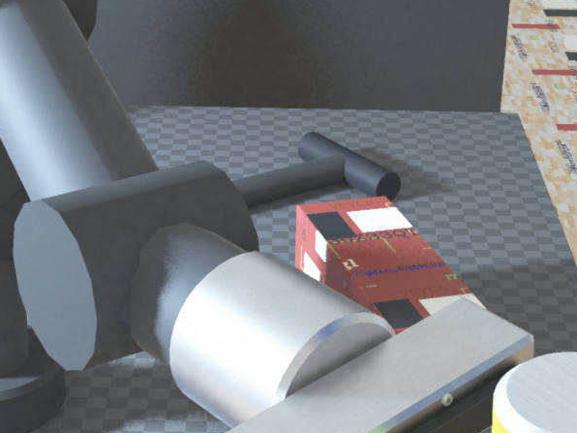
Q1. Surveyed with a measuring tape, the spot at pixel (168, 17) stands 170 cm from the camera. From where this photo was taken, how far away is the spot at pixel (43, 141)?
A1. 75.8 cm.

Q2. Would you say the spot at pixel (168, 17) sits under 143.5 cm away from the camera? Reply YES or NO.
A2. NO.

